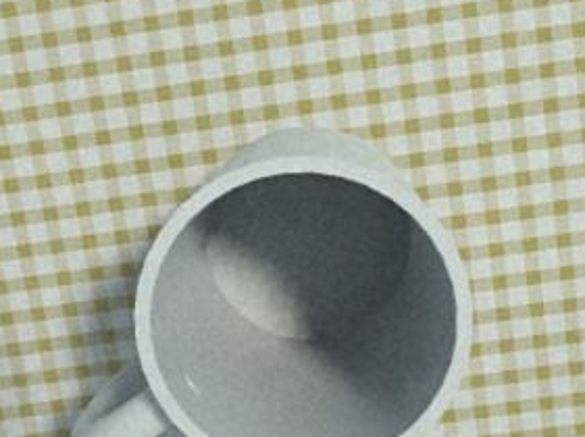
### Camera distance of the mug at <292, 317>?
25.9 centimetres

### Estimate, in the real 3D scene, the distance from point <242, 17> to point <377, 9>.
3.8 centimetres

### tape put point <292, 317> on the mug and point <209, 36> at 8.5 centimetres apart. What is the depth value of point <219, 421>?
18.4 centimetres

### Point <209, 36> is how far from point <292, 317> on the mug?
8.5 centimetres

